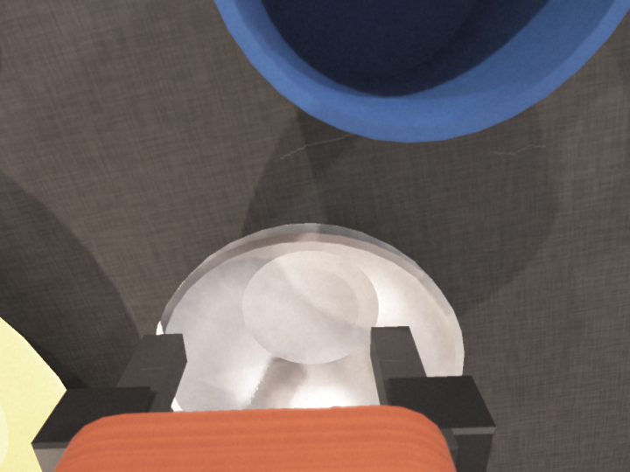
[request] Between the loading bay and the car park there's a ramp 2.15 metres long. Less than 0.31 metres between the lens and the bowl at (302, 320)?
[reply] Yes
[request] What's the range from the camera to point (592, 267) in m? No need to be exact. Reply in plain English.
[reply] Point (592, 267) is at a depth of 0.19 metres.
